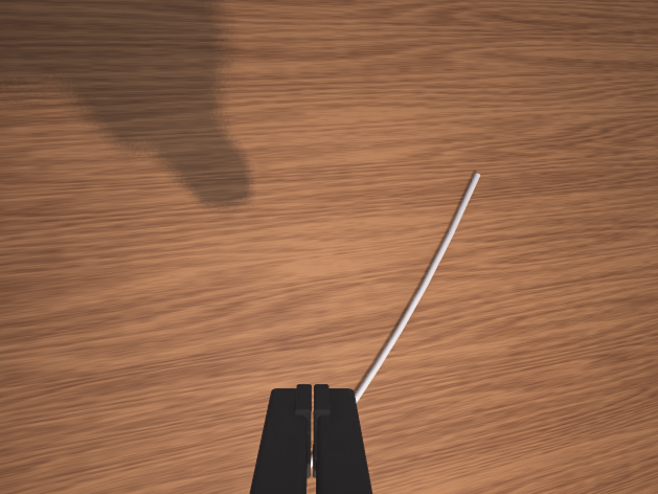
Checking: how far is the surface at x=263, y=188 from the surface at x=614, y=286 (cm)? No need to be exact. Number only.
33

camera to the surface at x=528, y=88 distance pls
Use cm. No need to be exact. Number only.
33

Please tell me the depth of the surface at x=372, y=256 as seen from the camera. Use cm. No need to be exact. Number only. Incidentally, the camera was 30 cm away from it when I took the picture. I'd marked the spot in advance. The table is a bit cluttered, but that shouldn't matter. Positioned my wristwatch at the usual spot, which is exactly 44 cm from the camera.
30

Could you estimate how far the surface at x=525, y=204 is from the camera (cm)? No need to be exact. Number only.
33

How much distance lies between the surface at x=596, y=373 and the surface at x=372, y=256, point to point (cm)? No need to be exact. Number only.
24

